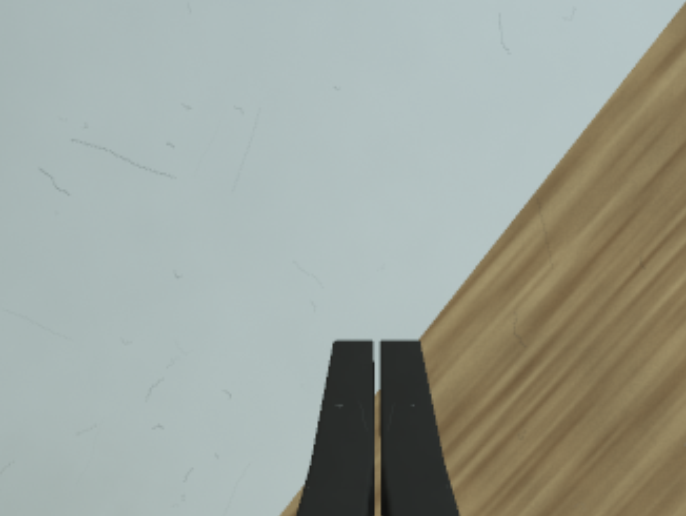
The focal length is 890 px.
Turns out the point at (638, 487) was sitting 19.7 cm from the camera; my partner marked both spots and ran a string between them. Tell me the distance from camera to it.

19.7 cm

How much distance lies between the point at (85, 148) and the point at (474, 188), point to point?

around 8 cm

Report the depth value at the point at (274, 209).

around 18.5 cm

